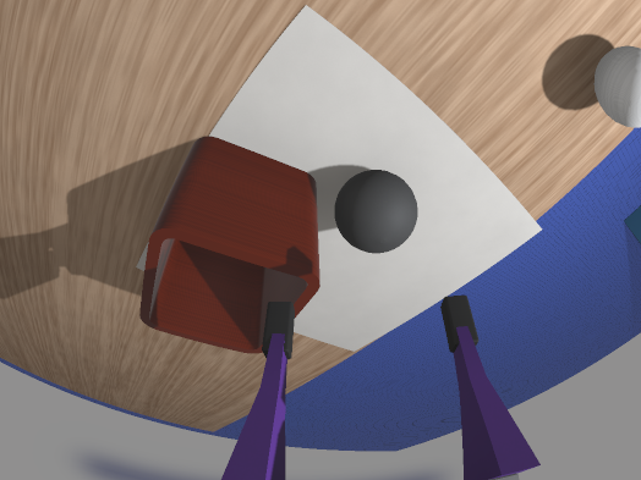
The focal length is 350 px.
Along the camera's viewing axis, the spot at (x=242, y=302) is 0.272 m out.
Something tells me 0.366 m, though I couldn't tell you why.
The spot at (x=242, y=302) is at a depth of 0.272 m.
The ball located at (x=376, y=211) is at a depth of 0.206 m.
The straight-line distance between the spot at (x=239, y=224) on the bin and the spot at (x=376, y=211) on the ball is 0.081 m.
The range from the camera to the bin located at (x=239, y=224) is 0.18 m.
